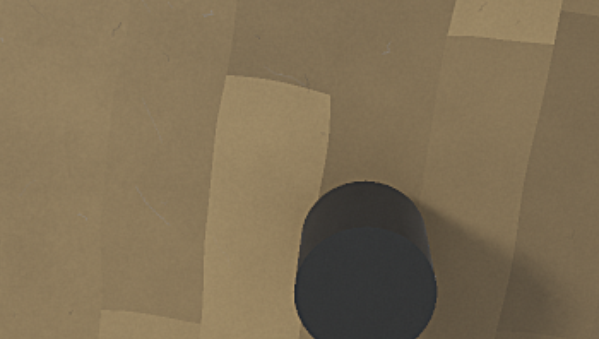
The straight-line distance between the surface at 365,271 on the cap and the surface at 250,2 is 7 centimetres.
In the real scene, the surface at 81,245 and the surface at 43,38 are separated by 5 centimetres, point to point.
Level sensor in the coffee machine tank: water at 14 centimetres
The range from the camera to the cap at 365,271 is 22 centimetres.
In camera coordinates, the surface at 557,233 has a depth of 25 centimetres.
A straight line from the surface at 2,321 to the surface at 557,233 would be 14 centimetres long.
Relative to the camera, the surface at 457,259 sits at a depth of 25 centimetres.
